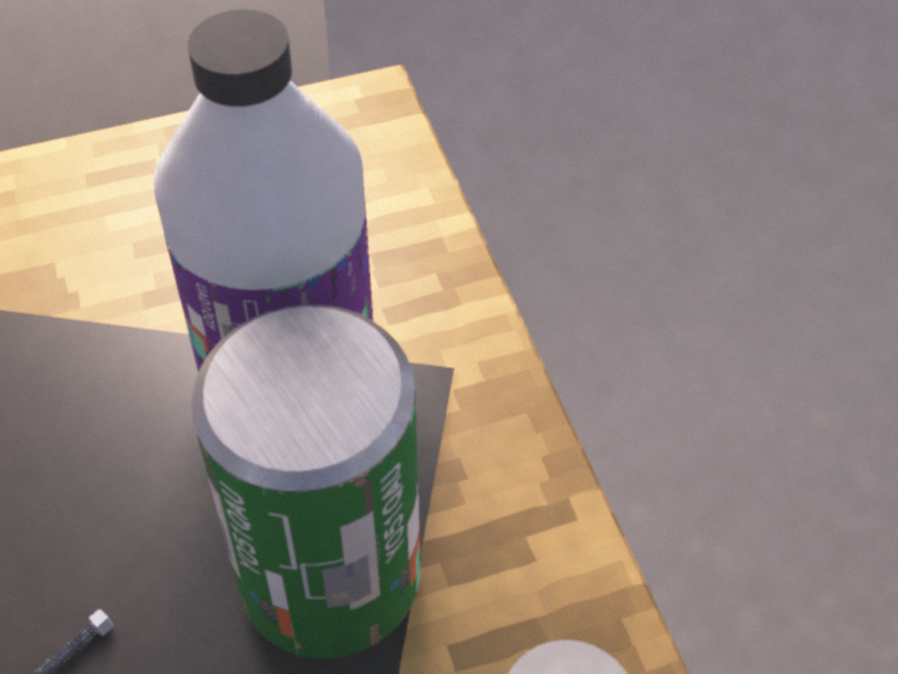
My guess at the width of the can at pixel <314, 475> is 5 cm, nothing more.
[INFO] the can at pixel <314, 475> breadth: 6 cm
